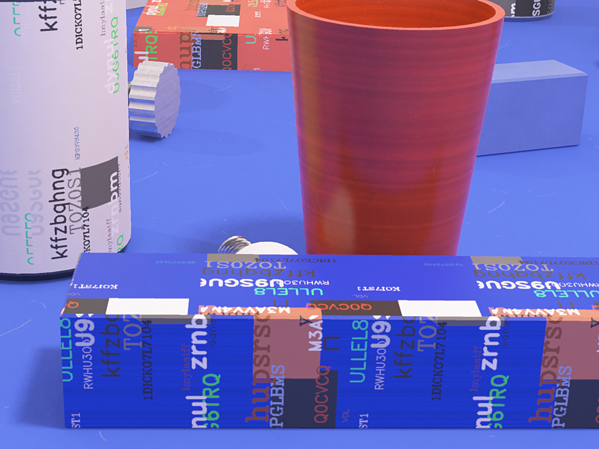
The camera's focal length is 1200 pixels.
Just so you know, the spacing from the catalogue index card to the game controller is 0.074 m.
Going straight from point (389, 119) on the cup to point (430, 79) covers 0.019 m.
